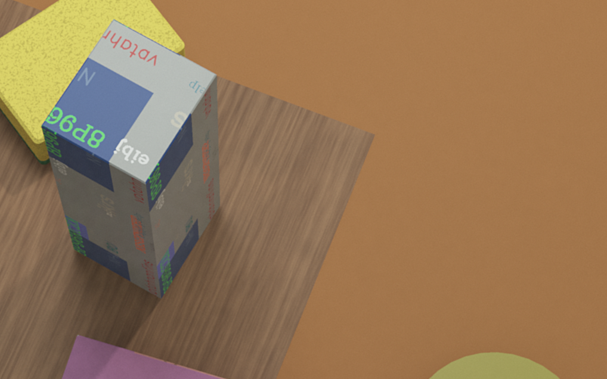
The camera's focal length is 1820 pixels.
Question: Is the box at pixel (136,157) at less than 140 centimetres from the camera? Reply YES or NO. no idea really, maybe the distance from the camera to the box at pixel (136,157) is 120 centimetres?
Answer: YES

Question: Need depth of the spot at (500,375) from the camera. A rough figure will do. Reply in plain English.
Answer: I'd estimate 110 centimetres.

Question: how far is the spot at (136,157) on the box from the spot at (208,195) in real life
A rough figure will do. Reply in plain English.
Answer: I get 17 centimetres.

